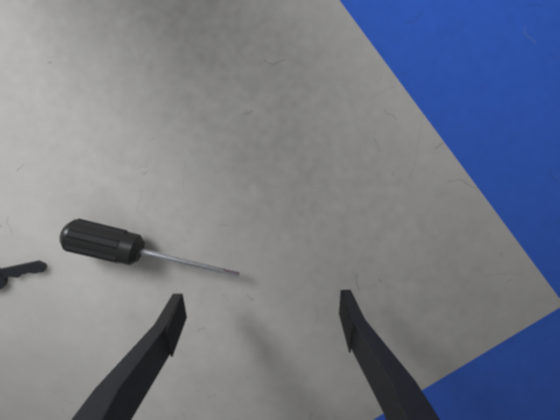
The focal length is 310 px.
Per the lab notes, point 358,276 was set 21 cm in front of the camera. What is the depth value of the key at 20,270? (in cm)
roughly 19.8 cm

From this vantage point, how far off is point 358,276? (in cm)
21 cm

